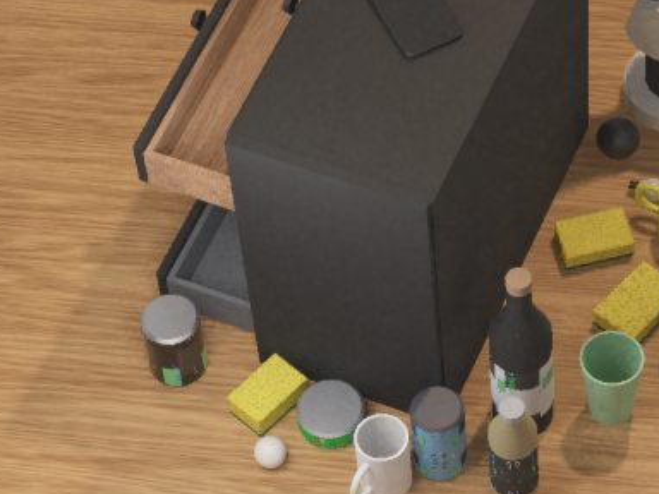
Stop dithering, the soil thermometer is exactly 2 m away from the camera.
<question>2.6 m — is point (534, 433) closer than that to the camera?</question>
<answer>no</answer>
